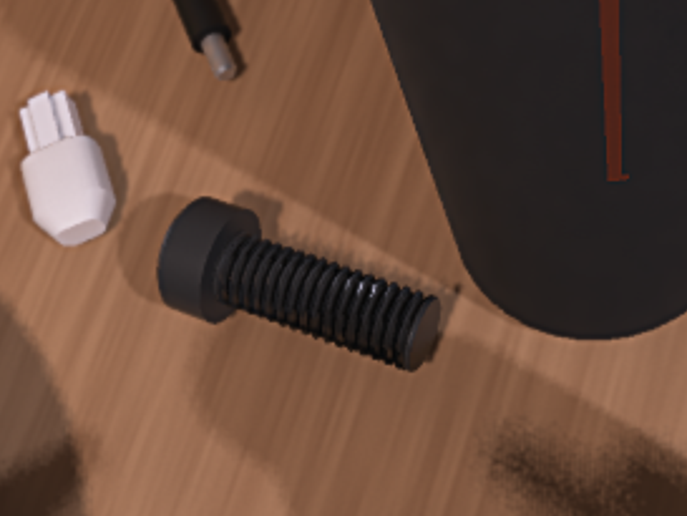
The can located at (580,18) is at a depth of 12.5cm.
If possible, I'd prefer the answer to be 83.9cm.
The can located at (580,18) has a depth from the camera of 12.5cm.
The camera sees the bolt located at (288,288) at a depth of 22.6cm.
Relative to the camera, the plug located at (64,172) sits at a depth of 25.5cm.
